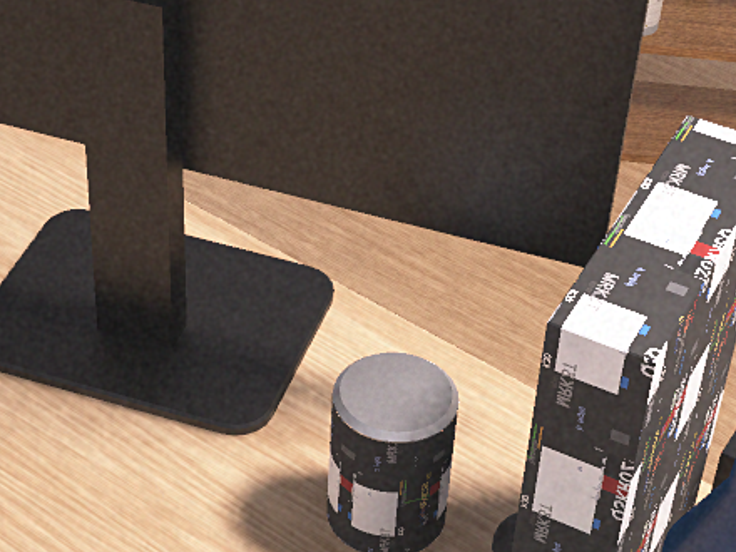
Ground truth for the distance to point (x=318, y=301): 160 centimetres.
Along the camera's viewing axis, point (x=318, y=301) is 160 centimetres out.
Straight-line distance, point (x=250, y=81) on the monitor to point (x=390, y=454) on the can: 29.9 centimetres.
